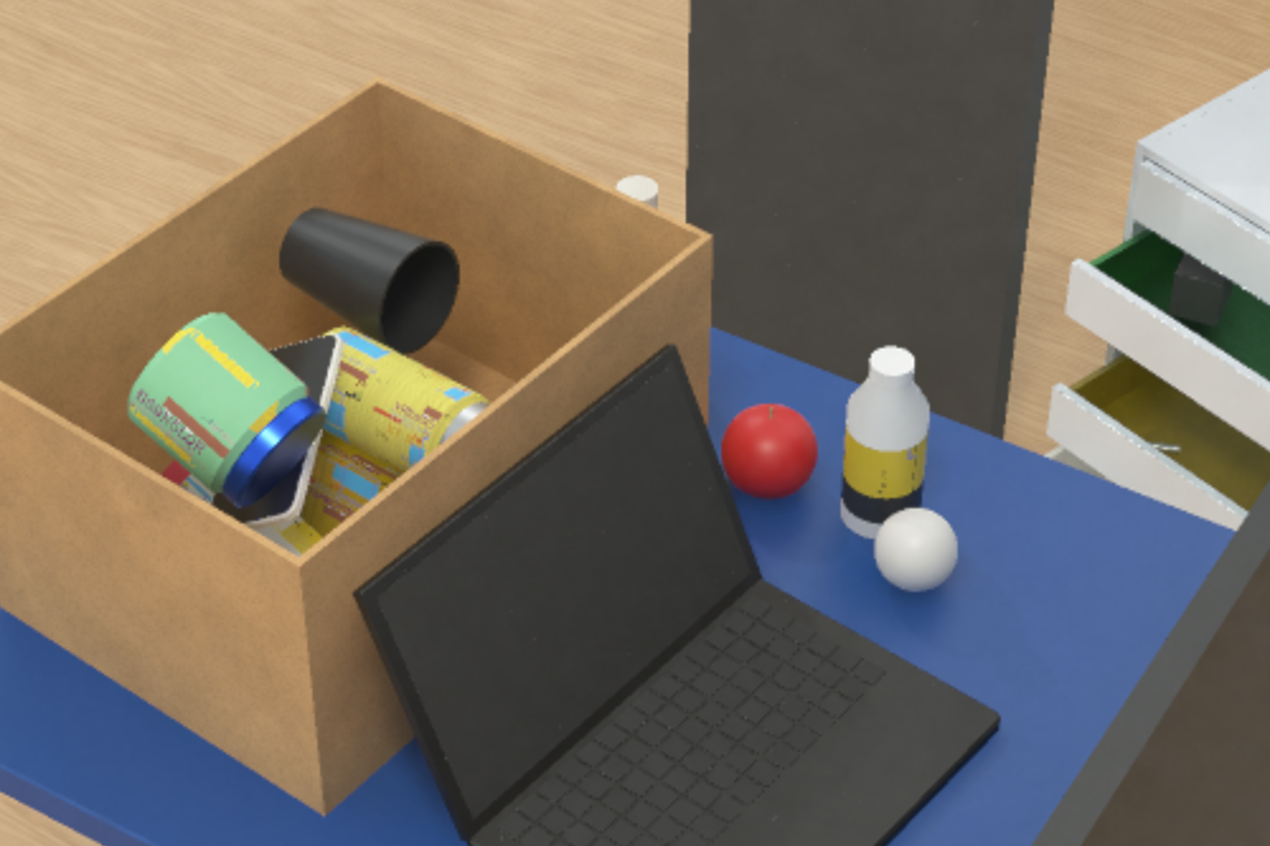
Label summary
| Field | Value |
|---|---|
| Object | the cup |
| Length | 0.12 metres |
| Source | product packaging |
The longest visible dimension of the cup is 0.12 metres.
